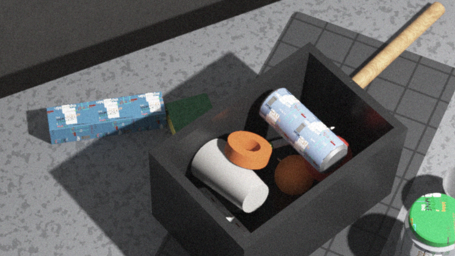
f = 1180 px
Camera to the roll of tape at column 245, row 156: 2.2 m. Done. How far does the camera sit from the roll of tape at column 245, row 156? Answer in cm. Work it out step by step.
Depth = 220.0 cm (as stated)
So the depth is 220.0 cm.
